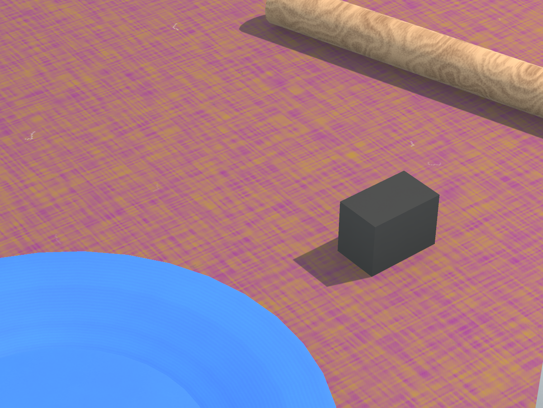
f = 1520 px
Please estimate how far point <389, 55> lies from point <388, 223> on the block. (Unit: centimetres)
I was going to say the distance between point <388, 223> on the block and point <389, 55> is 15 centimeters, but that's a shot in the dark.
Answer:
16.9
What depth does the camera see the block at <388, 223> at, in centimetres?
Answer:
68.5
